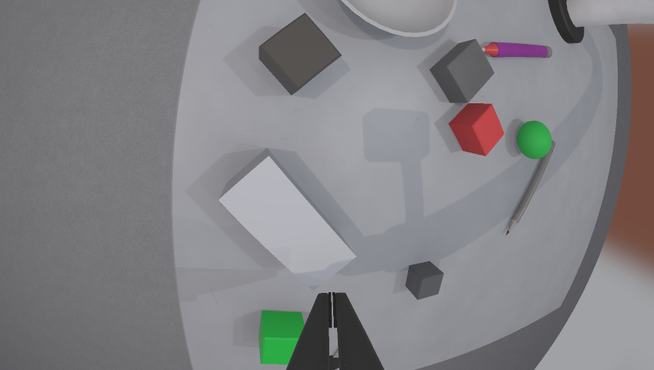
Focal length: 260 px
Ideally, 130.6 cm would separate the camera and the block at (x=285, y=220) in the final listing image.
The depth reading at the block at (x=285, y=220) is 14.5 cm.
